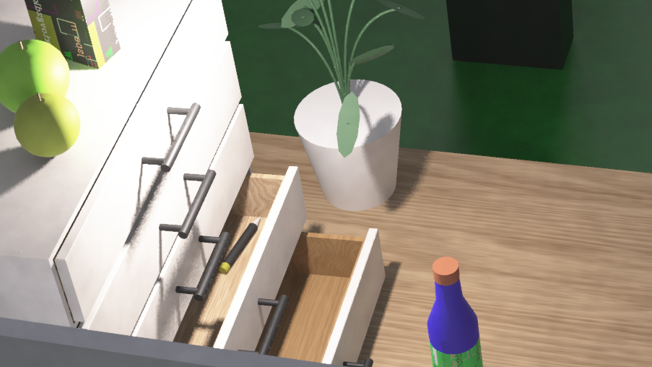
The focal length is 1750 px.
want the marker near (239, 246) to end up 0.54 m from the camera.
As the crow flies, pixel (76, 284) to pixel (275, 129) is 1.93 m.
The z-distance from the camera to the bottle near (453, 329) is 2.04 m.
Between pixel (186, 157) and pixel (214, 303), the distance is 0.25 m.
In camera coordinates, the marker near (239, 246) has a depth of 2.24 m.
